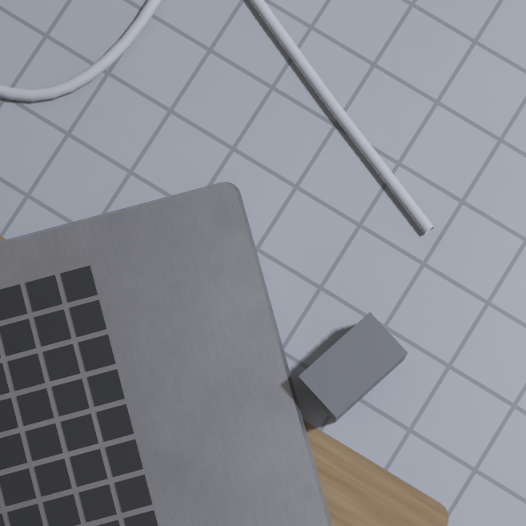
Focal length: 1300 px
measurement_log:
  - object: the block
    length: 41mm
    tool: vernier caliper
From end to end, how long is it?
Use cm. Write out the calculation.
Actual size = 4.1 cm (from the question)
Answer: 4.1 cm
